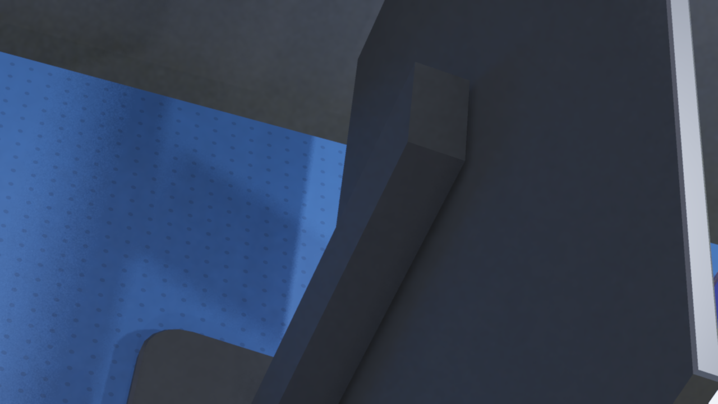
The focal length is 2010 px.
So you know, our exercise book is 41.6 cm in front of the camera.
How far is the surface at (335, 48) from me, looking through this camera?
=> approx. 128.4 cm
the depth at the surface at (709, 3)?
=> approx. 126.3 cm
